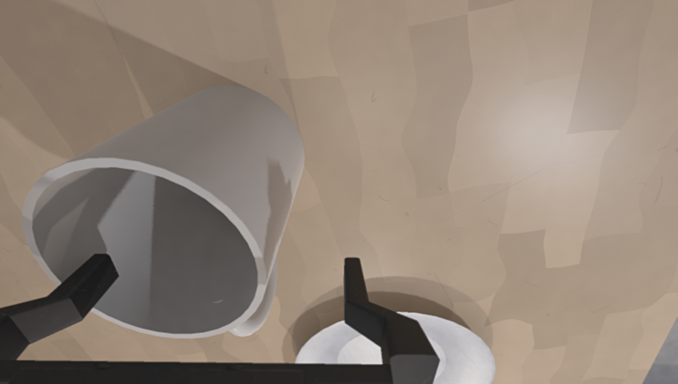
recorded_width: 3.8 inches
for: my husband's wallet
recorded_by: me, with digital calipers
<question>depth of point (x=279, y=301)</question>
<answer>10.5 inches</answer>
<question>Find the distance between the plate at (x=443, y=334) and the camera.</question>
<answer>10.4 inches</answer>
